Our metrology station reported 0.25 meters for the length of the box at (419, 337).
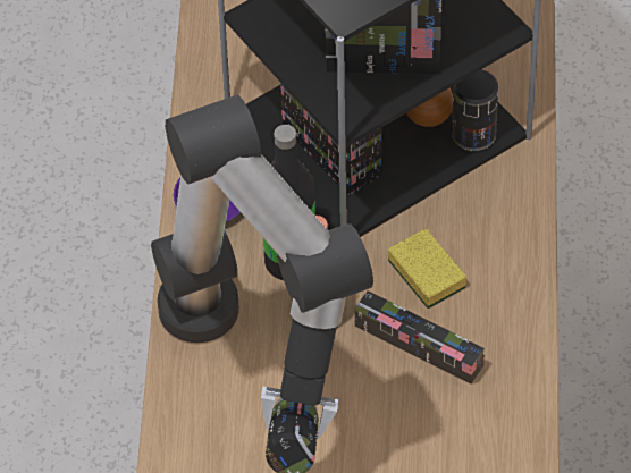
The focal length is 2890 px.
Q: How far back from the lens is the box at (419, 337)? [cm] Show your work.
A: True span = 25.0 cm (given)
Endpoints: (356, 305), (481, 368)
Apparent span = √((481 − 356)² + (368 − 305)²) = 140 px
Depth = focal length × true span ÷ apparent span = 2890 × 25.0 ÷ 140 = 516.1 cm
